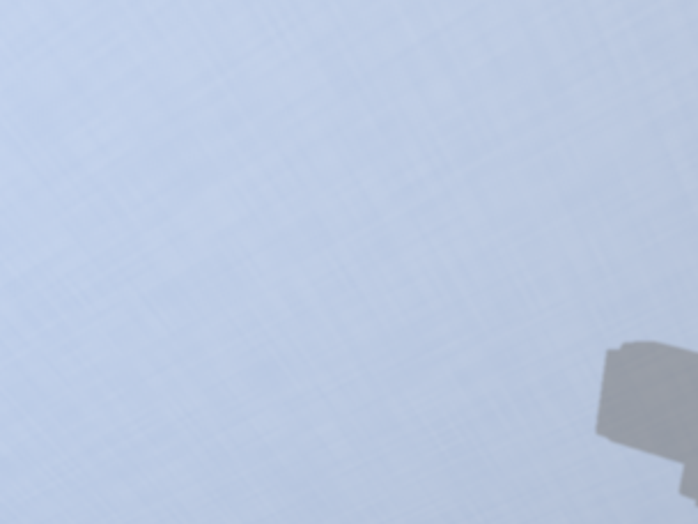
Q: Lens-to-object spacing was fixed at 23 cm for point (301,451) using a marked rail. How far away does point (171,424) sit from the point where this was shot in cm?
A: 22.8cm.
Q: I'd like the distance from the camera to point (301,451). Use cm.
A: The camera is 23cm from point (301,451).
